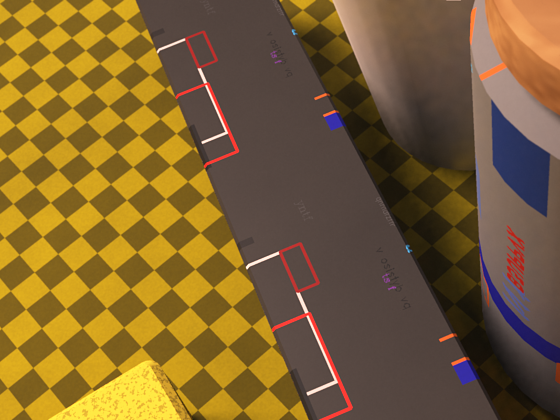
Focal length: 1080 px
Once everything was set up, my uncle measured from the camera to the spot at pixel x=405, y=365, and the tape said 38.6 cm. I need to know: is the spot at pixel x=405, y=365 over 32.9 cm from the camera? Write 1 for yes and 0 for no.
1
